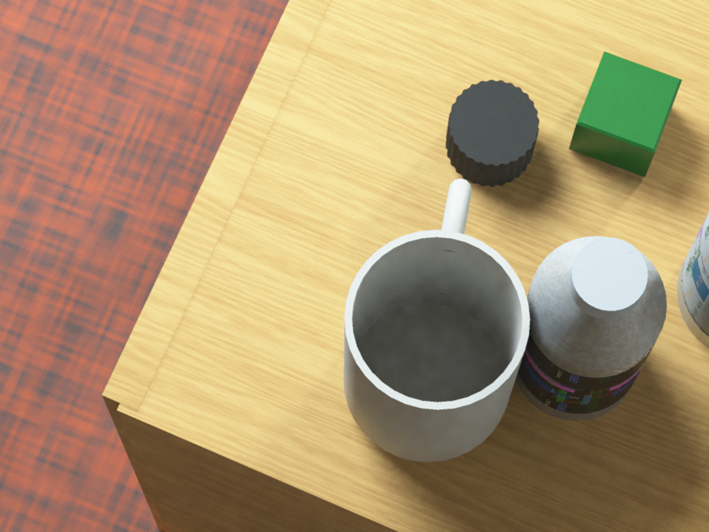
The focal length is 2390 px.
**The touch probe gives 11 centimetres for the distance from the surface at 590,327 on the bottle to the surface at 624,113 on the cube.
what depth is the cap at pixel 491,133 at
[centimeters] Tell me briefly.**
The cap at pixel 491,133 sits 79.7 centimetres from the camera.

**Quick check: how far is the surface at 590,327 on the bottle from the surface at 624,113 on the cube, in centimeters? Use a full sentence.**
In the real scene, the surface at 590,327 on the bottle and the surface at 624,113 on the cube are separated by 11 centimetres, point to point.

